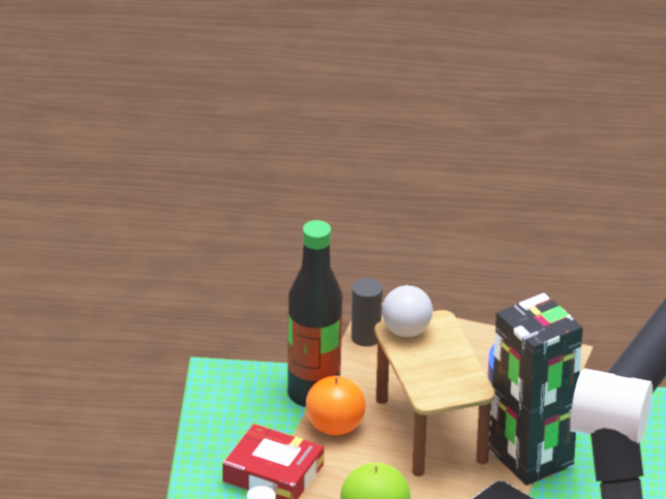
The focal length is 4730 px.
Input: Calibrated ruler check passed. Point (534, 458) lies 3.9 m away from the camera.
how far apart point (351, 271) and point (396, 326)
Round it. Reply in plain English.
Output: 1.4 m
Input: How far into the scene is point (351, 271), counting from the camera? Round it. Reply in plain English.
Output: That's 5.3 m.
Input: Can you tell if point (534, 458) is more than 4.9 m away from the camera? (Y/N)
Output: N
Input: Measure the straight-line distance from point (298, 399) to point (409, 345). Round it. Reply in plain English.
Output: 0.1 m
